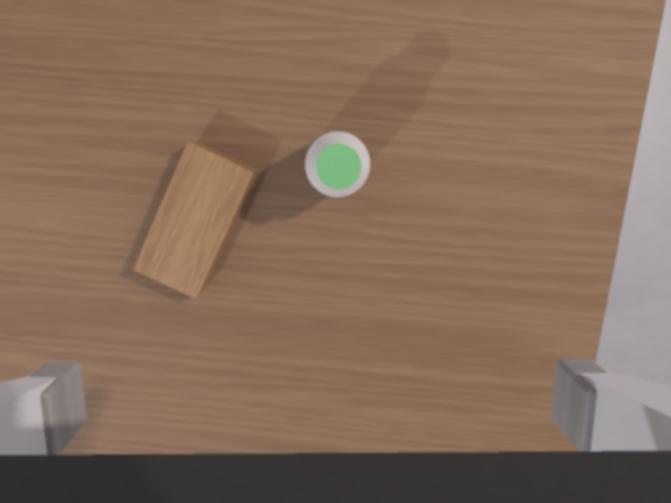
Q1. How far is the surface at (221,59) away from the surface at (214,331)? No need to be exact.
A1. around 23 cm

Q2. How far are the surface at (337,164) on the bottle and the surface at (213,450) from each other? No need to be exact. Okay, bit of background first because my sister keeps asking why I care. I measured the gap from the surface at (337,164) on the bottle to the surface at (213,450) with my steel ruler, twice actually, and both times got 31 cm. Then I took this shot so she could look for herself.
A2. 31 cm

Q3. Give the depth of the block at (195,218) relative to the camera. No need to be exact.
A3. around 43 cm

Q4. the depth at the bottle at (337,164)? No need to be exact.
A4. around 36 cm

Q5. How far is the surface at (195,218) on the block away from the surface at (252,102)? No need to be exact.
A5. around 11 cm

